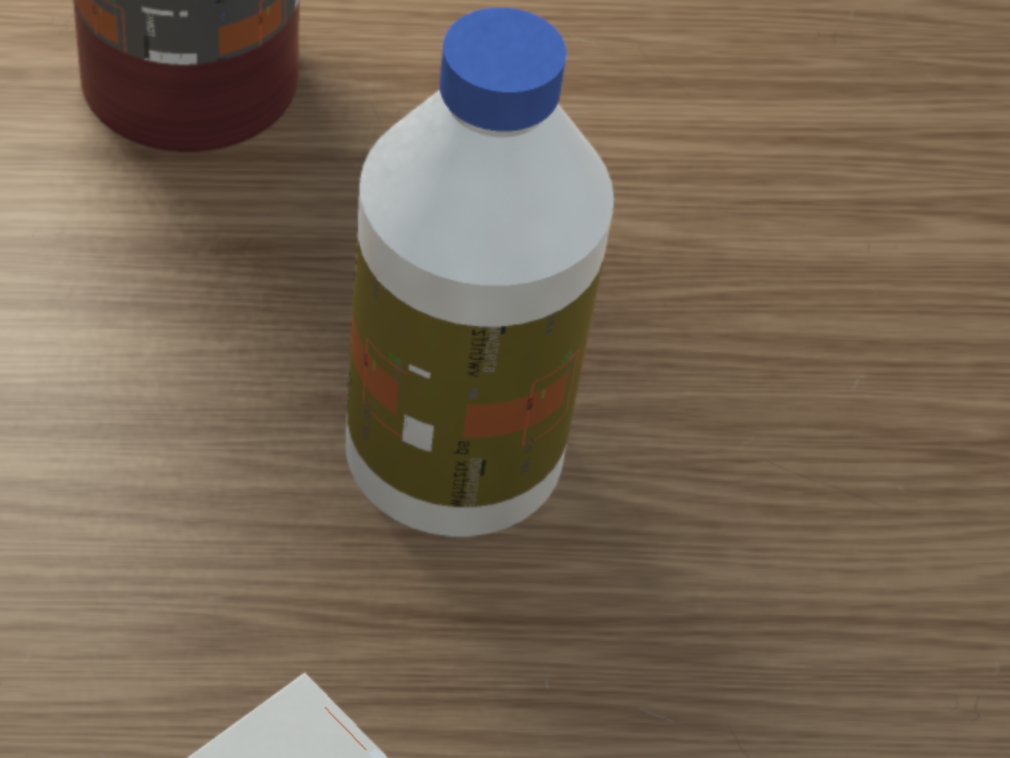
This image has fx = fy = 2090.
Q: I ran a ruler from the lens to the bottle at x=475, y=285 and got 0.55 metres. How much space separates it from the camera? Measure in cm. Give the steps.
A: Distance from the camera = 55.0 cm (as stated)
So the depth is 55.0 cm.
